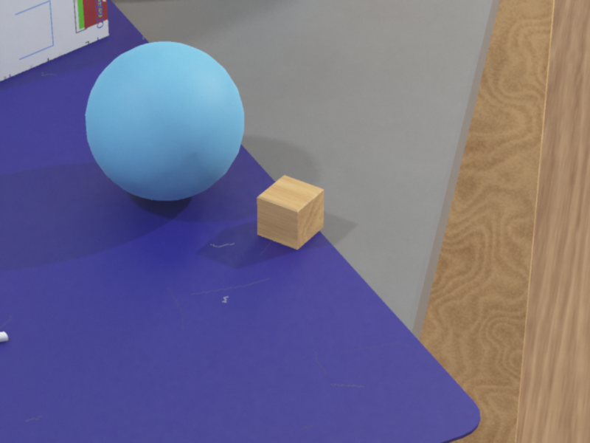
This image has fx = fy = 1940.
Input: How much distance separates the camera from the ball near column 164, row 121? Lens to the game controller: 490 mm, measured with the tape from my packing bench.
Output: 784 mm
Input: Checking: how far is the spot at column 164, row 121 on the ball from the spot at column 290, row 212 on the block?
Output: 63 mm
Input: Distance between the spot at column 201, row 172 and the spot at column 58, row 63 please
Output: 157 mm
